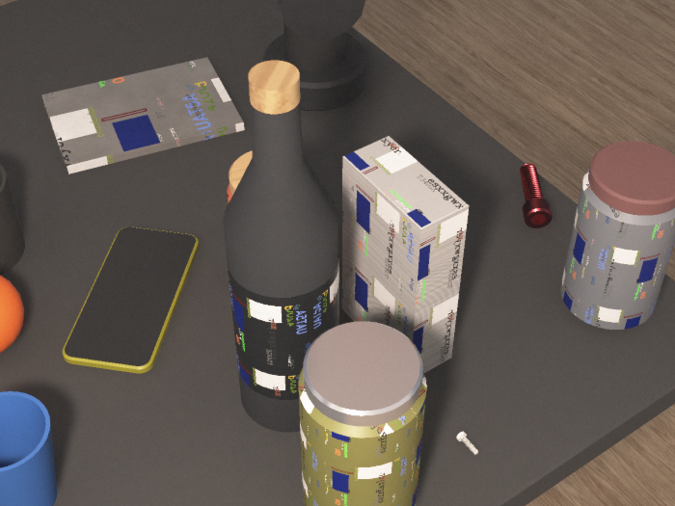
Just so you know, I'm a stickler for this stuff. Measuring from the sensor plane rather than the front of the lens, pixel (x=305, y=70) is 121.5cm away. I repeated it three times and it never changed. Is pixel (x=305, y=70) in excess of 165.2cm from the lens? no
